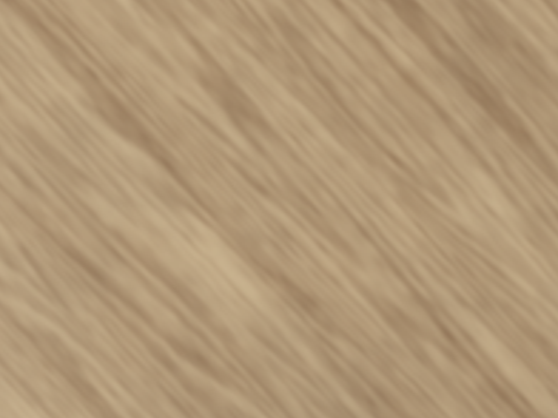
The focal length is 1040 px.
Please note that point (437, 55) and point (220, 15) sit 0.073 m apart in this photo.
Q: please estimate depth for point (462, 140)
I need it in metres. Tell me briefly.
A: The depth at point (462, 140) is 0.358 m.
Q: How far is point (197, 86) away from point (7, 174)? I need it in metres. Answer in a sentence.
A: A straight line from point (197, 86) to point (7, 174) would be 0.073 m long.
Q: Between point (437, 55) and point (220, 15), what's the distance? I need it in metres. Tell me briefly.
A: The distance from point (437, 55) to point (220, 15) is 0.073 m.
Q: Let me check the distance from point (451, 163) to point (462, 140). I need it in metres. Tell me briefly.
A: The Euclidean distance from point (451, 163) to point (462, 140) measures 0.008 m.
